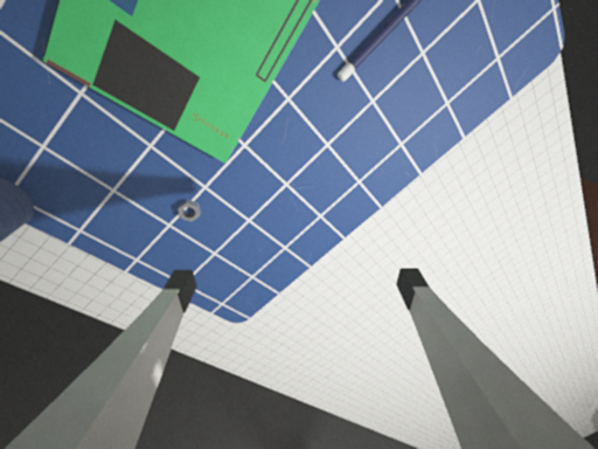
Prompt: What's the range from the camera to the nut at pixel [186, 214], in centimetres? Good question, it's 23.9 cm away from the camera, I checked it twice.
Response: 23.9 cm

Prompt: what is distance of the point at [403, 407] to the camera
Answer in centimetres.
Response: 55.9 cm

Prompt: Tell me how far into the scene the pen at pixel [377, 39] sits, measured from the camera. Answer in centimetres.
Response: 19.6 cm

